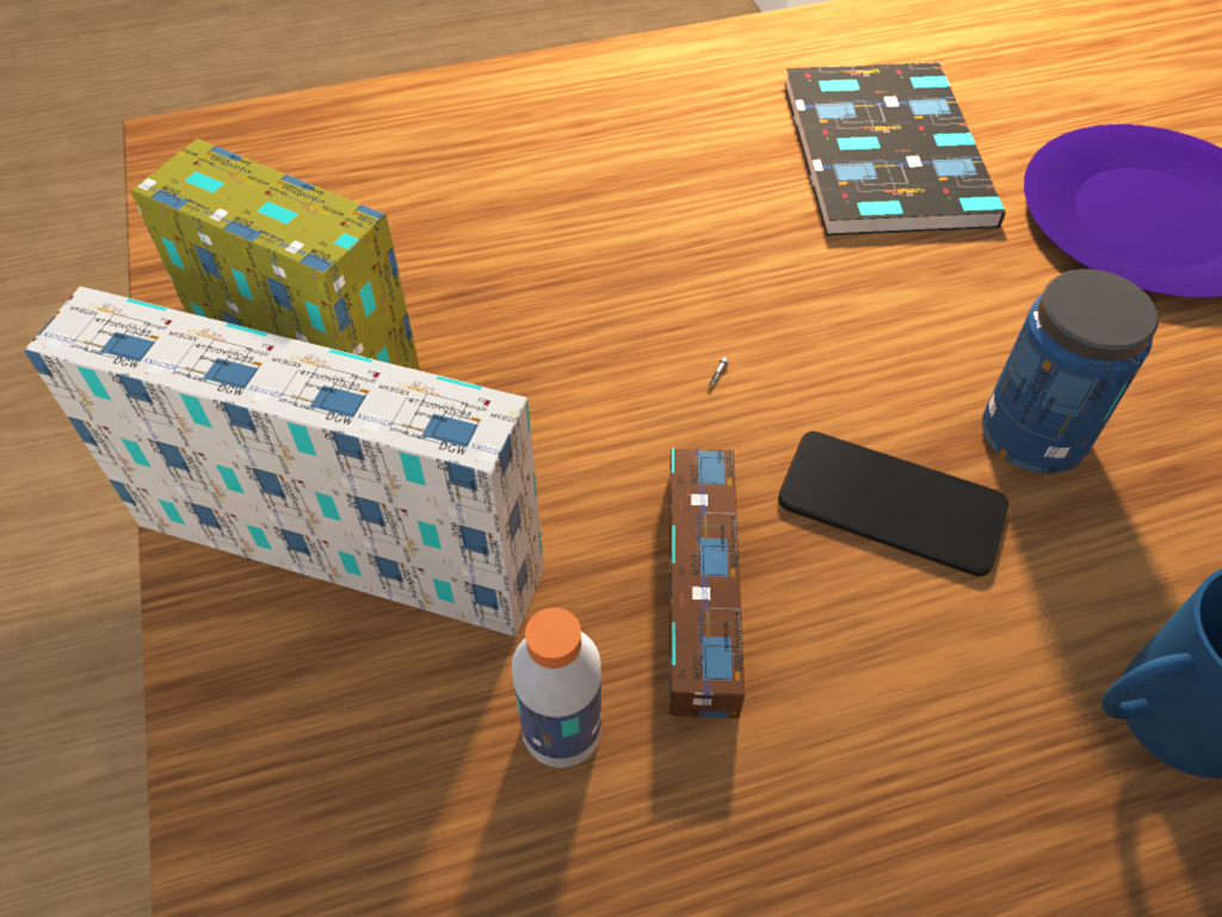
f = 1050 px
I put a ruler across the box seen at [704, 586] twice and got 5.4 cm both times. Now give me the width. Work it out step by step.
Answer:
Actual size: about 5.4 cm, as given
No estimate is needed, so the answer is 5.4 cm.
